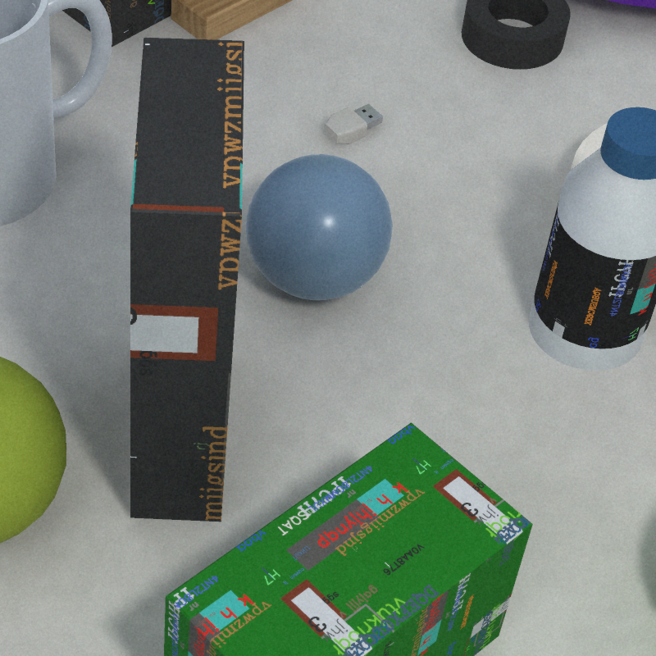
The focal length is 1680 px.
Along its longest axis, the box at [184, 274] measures 19.9 cm.
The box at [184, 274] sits 59.2 cm from the camera.
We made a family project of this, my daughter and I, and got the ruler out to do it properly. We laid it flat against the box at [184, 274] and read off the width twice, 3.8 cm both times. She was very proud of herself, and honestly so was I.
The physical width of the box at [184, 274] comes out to 3.8 cm.
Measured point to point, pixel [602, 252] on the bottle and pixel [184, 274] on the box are 21.4 cm apart.
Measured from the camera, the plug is 86.4 cm away.
